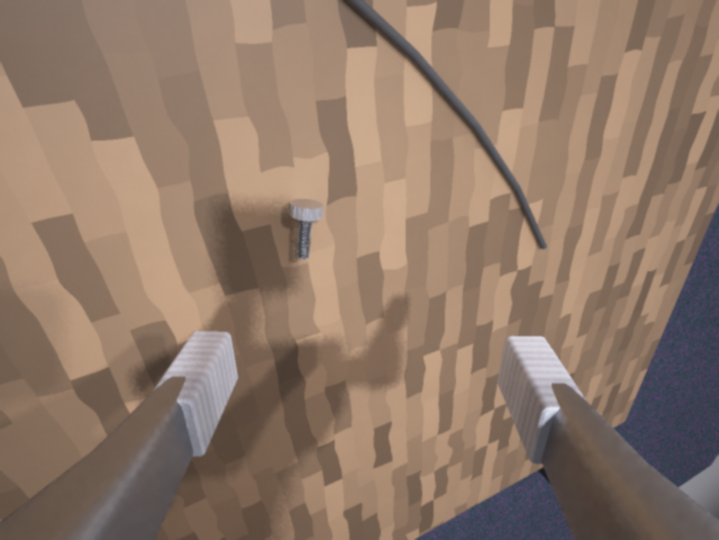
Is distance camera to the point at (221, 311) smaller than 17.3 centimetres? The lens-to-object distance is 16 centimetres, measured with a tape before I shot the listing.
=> yes
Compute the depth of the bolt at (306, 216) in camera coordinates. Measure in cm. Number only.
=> 14.4
